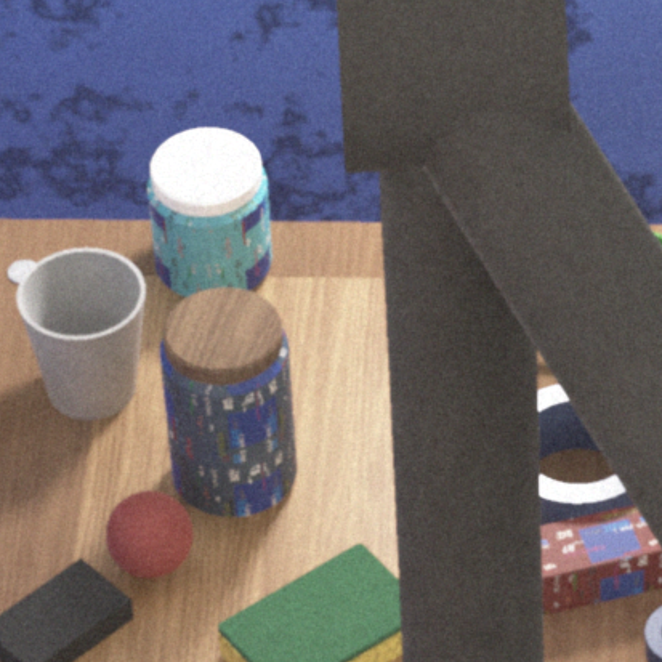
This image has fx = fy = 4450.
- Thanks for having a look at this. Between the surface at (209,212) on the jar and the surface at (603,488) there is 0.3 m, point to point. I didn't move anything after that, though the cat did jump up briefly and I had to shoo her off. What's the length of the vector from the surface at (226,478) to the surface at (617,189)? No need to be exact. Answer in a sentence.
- It comes to 0.7 m.
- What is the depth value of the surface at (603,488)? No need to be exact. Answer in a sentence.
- That's 2.5 m.
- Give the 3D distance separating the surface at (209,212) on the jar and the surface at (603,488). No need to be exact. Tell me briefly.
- Straight line: 0.3 m.
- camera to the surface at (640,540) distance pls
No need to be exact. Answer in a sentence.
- The depth is 2.5 m.
